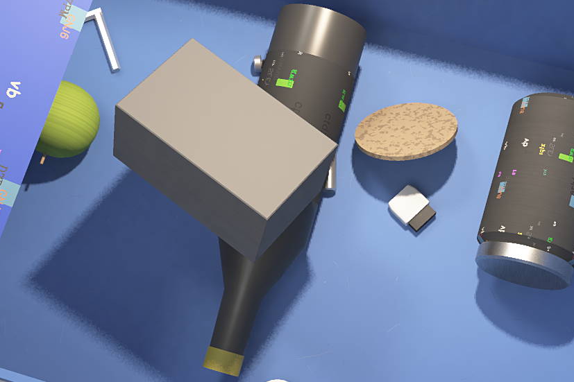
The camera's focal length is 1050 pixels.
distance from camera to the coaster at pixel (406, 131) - 34.5 inches
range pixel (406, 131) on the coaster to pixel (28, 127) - 12.3 inches
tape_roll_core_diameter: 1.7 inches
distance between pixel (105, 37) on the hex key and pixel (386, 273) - 13.1 inches
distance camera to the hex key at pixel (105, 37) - 37.8 inches
